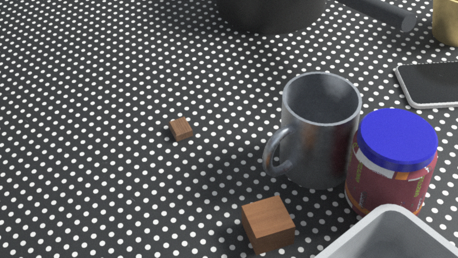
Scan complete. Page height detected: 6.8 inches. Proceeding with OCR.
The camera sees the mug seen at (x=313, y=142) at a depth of 21.6 inches.
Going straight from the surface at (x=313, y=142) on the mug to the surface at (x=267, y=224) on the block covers 3.6 inches.
